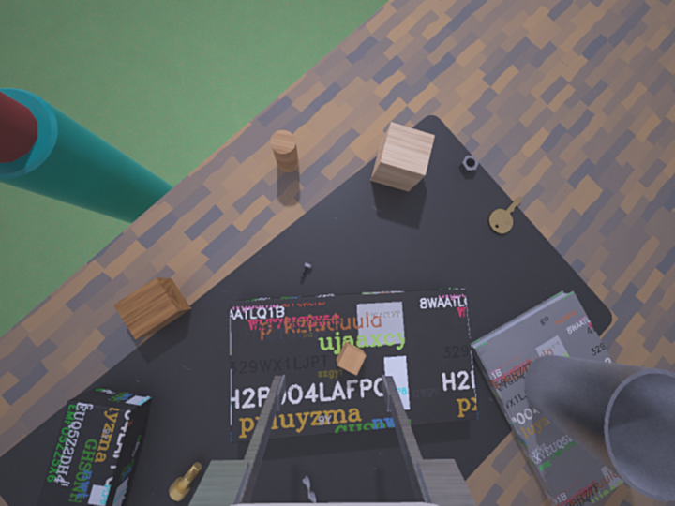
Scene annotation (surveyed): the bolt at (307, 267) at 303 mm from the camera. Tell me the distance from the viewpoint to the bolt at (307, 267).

303 mm

